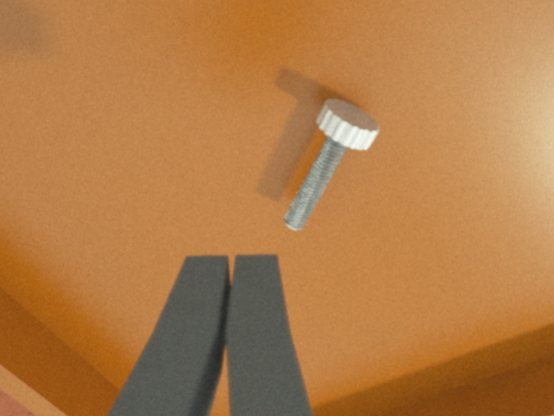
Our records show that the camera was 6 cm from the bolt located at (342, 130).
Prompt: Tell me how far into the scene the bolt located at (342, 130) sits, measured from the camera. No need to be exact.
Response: 6 cm.

